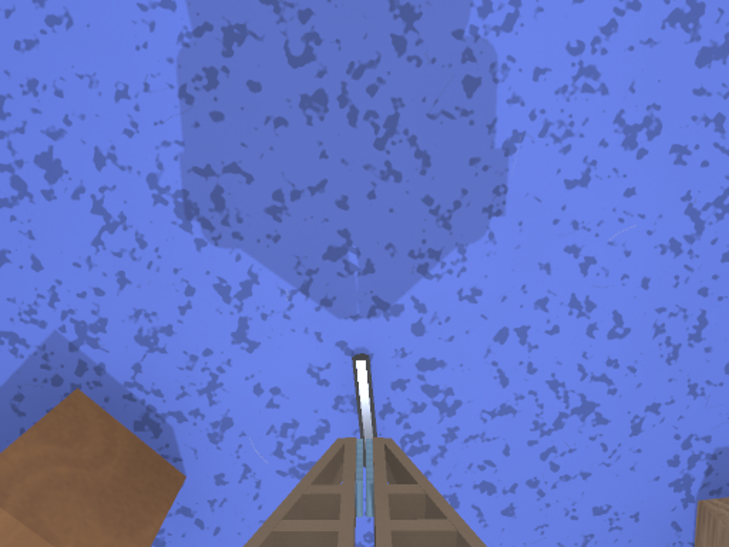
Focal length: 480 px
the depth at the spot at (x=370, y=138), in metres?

The distance from the camera to the spot at (x=370, y=138) is 0.137 meters.

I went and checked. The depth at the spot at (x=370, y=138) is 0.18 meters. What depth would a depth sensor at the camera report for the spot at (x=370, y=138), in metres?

The distance between the lens and the spot at (x=370, y=138) is 0.18 meters.

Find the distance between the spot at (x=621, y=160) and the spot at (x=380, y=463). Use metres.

The straight-line distance between the spot at (x=621, y=160) and the spot at (x=380, y=463) is 0.143 meters.

